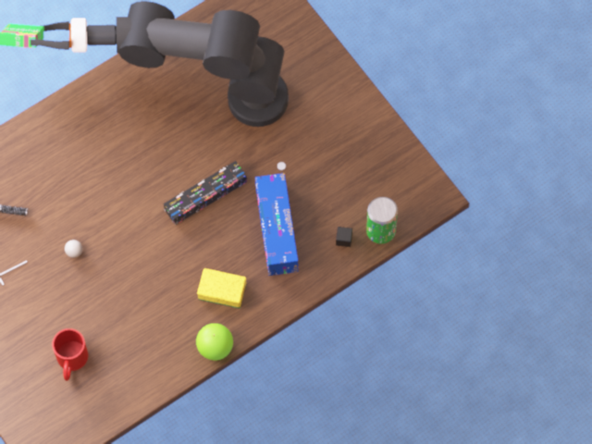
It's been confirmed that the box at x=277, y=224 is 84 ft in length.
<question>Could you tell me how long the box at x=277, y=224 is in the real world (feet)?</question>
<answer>That 84 ft doesn't fit this picture. I'd estimate 0.7 ft.</answer>
